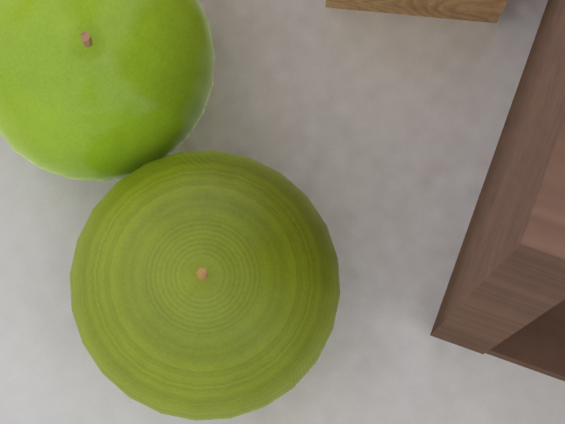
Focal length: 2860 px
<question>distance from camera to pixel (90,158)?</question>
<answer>Looks like 756 millimetres.</answer>
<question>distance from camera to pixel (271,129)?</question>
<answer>Estimated at 802 millimetres.</answer>
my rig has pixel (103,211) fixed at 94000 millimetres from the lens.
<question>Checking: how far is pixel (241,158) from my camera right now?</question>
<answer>That's 757 millimetres.</answer>
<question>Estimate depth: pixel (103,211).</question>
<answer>Roughly 750 millimetres. The 94000 millimetres figure must have the wrong number or unit.</answer>
